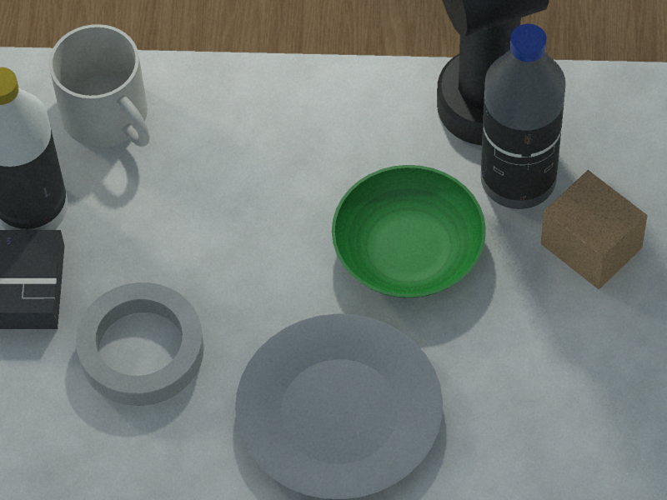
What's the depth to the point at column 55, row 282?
2.12 metres
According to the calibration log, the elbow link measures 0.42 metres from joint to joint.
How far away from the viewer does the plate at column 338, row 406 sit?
2.07 metres
